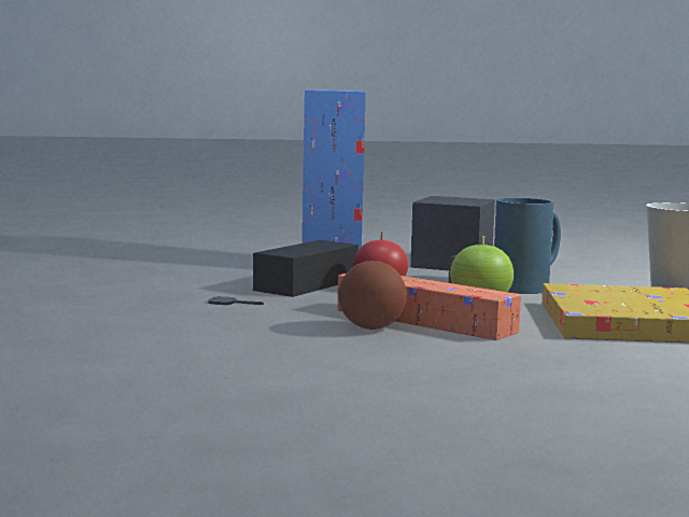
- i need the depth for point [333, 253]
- 1219 mm.
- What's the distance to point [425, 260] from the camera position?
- 1360 mm.
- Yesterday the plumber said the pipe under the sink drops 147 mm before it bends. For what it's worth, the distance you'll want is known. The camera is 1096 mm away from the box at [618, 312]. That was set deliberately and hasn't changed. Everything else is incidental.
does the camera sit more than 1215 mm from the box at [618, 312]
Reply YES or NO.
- NO.
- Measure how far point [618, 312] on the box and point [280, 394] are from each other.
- 417 mm.
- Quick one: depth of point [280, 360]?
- 973 mm.
